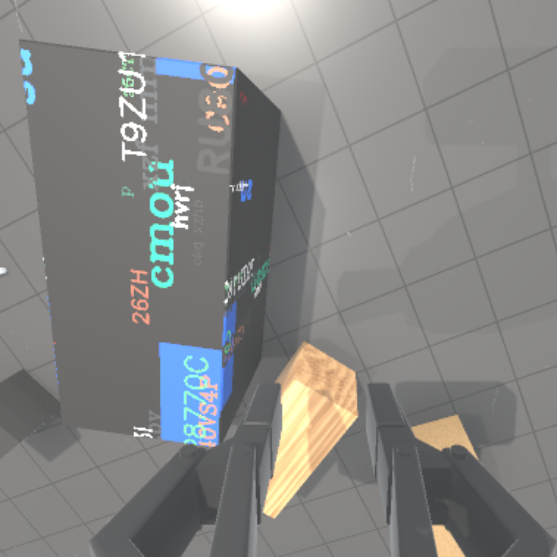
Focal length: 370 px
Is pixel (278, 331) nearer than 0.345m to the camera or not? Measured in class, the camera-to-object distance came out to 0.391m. nope
